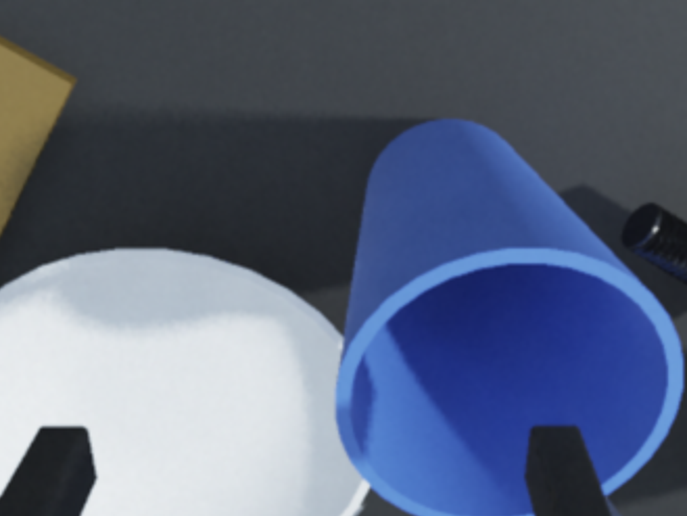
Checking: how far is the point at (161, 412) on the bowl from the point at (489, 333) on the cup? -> Roughly 124 millimetres in a straight line.
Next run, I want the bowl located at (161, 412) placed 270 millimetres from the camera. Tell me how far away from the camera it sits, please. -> That's 286 millimetres.
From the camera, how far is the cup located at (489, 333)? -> 227 millimetres, roughly.
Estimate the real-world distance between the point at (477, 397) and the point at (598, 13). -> About 113 millimetres apart.
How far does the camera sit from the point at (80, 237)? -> Somewhere near 258 millimetres.
